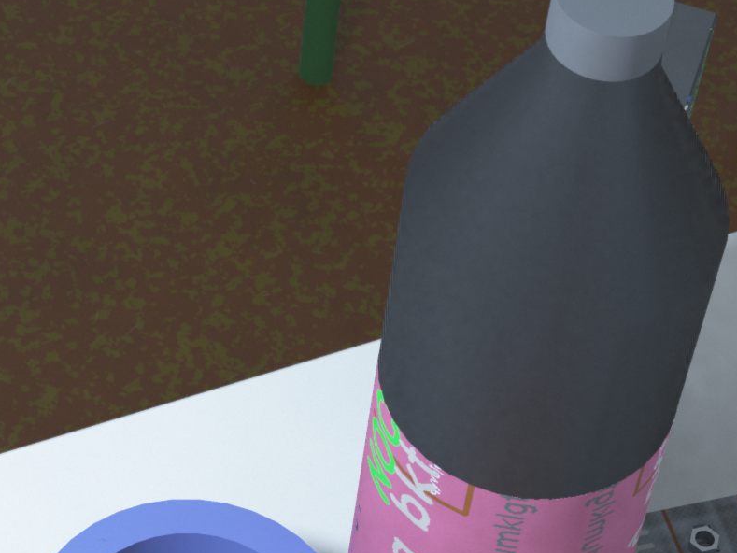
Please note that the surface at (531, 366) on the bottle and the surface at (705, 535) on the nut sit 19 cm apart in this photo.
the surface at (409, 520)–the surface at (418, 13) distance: 117 cm
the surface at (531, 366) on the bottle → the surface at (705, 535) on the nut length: 19 cm
